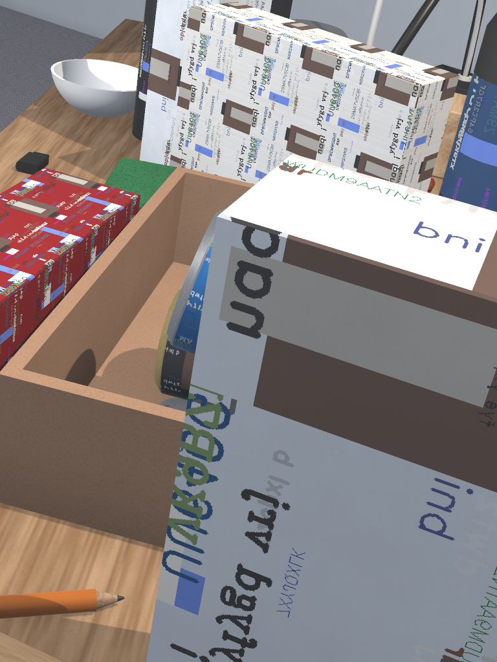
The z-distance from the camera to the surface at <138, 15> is 181.7 inches.
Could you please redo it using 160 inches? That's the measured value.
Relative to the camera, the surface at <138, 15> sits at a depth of 160 inches.
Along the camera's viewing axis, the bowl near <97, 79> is 35.5 inches out.
